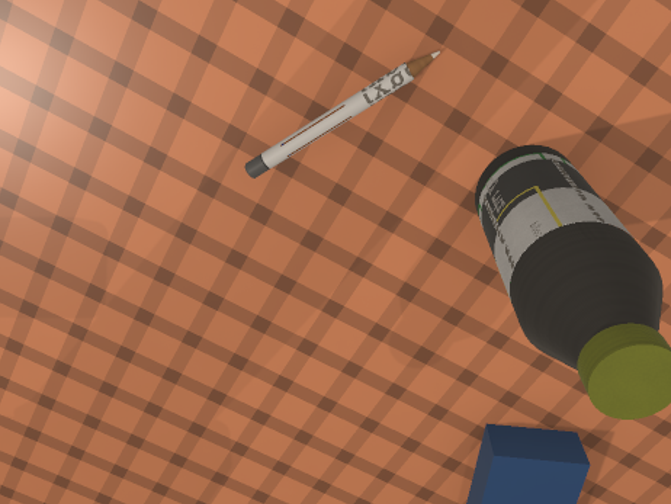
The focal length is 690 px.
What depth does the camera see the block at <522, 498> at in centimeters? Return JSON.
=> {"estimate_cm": 43.7}
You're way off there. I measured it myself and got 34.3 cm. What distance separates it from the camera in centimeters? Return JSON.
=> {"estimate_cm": 34.3}
